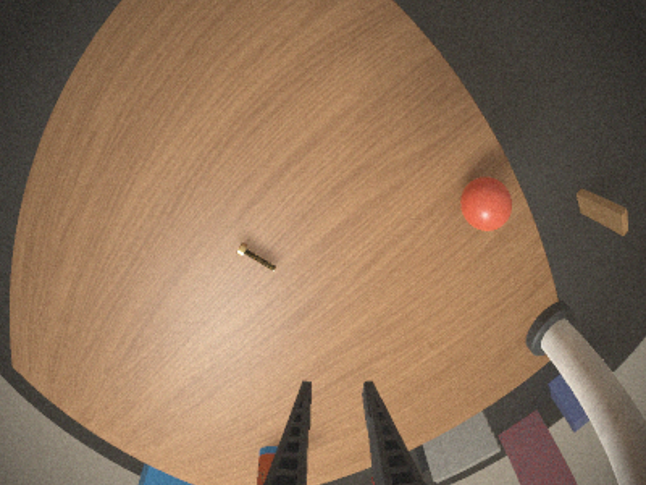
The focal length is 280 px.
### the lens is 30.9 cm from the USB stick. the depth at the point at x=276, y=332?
The range from the camera to the point at x=276, y=332 is 28.2 cm.

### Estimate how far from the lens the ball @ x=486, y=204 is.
In camera coordinates, the ball @ x=486, y=204 has a depth of 19.2 cm.

